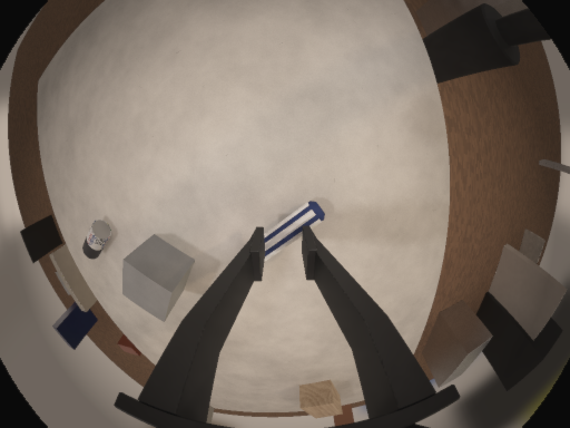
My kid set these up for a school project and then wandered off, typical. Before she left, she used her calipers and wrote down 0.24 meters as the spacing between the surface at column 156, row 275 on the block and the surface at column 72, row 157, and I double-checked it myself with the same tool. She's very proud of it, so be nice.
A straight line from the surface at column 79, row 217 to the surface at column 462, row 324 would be 2.98 meters long.
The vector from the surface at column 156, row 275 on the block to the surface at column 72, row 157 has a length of 0.24 meters.
